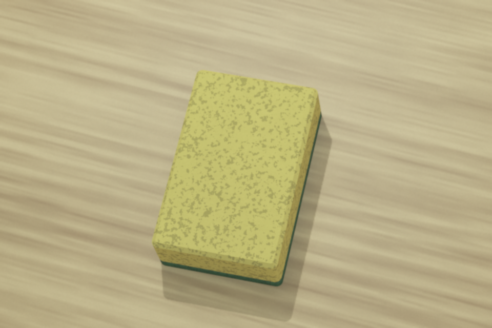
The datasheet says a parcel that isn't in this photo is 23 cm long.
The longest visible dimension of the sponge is 10.1 cm.
